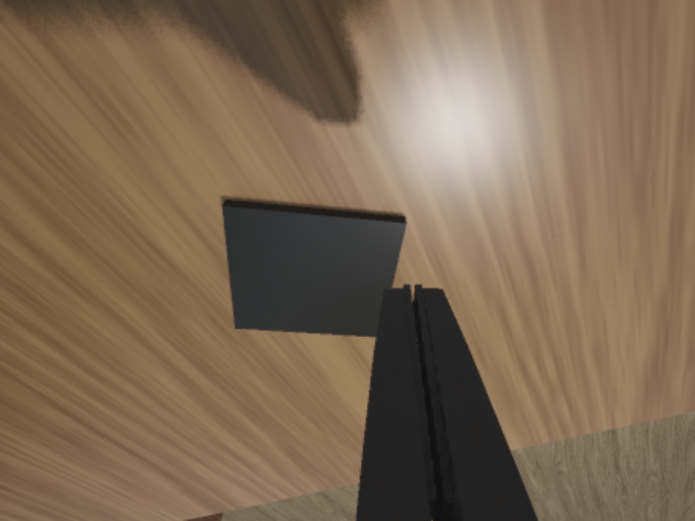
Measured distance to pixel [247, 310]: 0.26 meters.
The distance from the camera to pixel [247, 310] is 0.26 meters.
